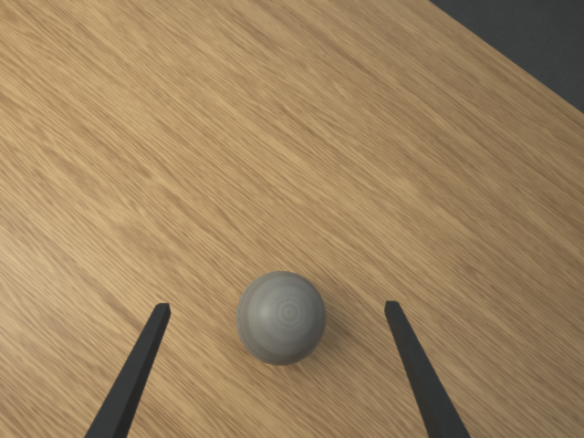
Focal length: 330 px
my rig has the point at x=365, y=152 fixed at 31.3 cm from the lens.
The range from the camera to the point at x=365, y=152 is 31.3 cm.
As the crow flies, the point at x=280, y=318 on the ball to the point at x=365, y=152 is 18.9 cm.
